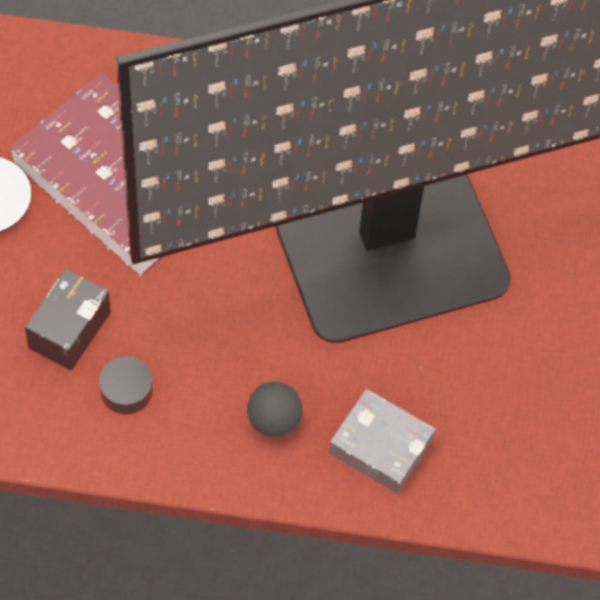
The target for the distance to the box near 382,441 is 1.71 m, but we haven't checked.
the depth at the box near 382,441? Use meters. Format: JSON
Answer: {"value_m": 2.08}
